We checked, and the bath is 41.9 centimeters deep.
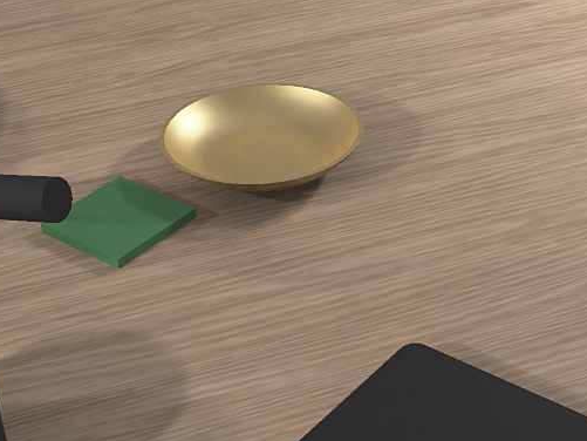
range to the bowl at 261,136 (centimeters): 73.8
